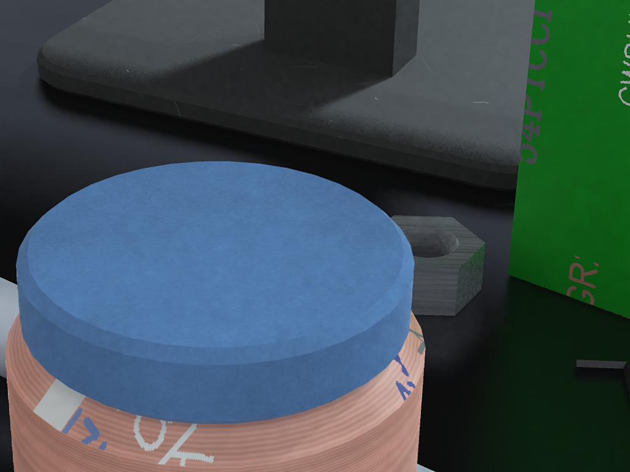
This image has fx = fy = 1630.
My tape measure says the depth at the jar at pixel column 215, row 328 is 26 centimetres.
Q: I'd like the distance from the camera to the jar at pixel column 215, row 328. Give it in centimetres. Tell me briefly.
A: The camera is 26 centimeters from the jar at pixel column 215, row 328.
